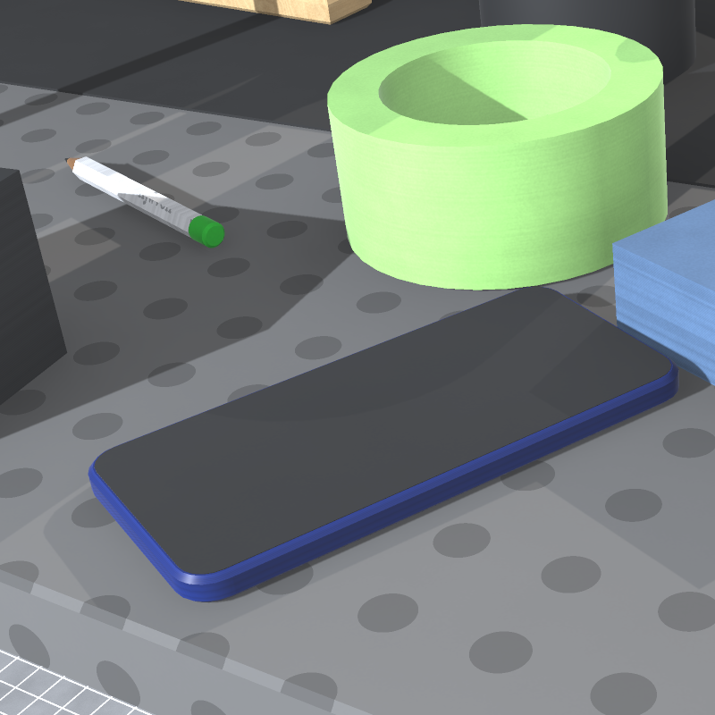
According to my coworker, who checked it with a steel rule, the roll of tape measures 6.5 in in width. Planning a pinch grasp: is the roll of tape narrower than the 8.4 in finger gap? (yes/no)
Yes.
